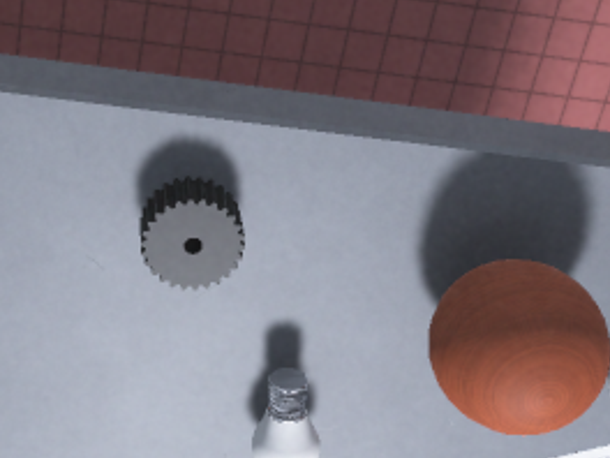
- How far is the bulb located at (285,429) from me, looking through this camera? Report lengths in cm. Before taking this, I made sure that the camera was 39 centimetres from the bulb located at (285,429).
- Depth: 39 centimetres.
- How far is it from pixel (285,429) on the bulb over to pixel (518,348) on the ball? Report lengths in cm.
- I get 8.9 centimetres.
